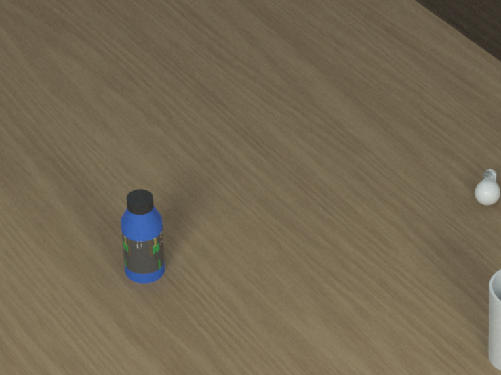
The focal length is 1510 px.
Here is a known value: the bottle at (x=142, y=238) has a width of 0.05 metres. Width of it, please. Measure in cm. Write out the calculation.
True span ≈ 5.0 cm (your figure)
Answer: 5.0 cm
